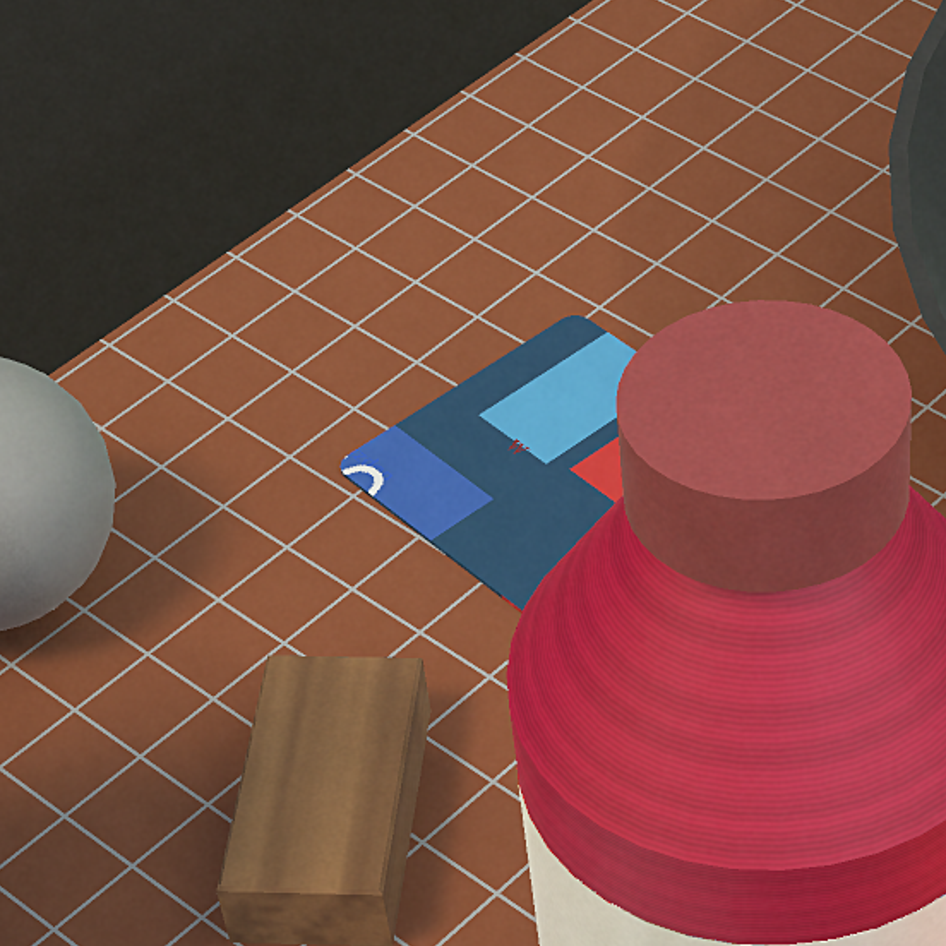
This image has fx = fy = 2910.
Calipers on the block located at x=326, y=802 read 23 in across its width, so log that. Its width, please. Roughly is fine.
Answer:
Roughly 1 in. The 23 in figure must have the wrong number or unit.
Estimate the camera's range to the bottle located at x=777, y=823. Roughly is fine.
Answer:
12 in
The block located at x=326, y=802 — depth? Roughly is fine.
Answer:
16 in
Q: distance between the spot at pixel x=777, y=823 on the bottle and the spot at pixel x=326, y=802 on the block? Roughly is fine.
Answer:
5 in
